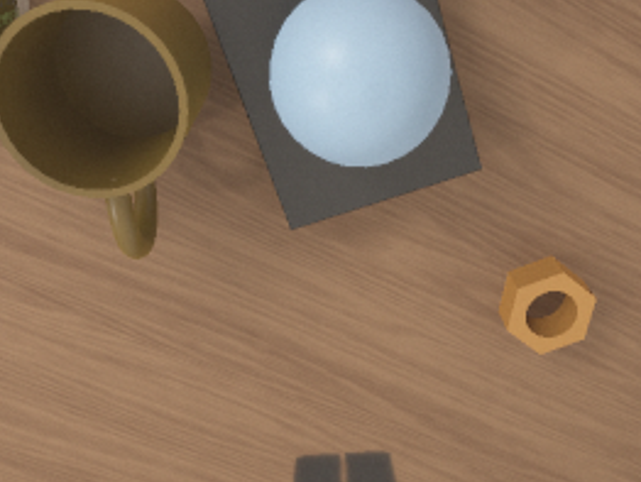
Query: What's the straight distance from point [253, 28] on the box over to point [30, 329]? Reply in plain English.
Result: Straight line: 18.9 cm.
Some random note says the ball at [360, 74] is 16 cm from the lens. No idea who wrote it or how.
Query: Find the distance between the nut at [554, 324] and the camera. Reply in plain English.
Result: That's 39.4 cm.
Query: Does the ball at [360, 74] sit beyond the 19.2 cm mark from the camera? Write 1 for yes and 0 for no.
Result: 1
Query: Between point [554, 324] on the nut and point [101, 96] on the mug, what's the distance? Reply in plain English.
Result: Looks like 23.8 cm.
